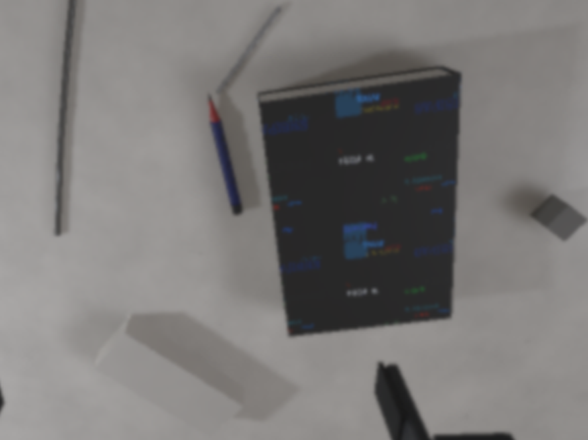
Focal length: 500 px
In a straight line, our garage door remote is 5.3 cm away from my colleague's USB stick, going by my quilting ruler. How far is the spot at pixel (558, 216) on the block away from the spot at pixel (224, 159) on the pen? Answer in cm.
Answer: around 26 cm
